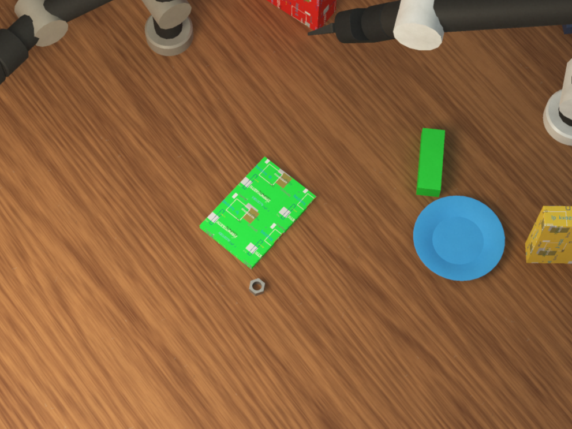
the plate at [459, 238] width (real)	0.16m
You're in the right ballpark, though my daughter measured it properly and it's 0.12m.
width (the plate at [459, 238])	0.12m
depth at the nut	1.66m
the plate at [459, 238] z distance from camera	1.7m
